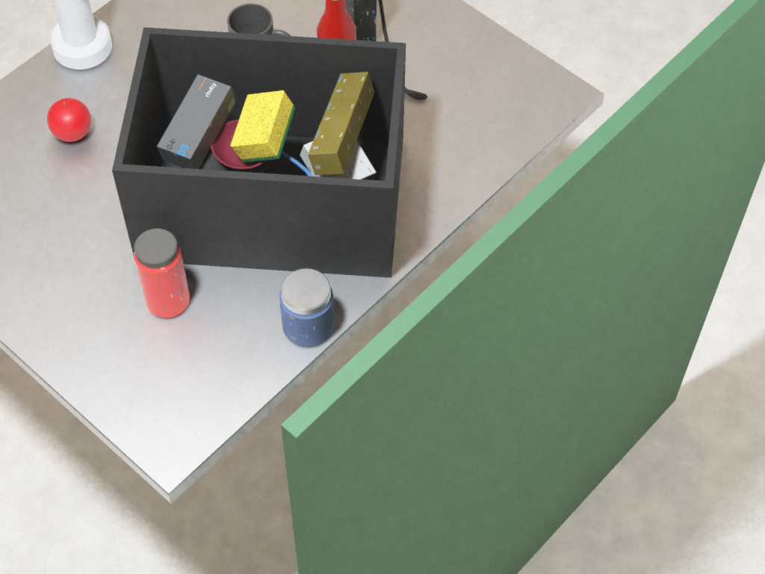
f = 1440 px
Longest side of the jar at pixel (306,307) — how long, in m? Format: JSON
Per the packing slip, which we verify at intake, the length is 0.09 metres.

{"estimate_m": 0.09}

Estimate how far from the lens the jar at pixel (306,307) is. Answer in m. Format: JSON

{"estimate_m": 1.57}

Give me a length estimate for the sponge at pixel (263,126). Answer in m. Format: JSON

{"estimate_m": 0.08}

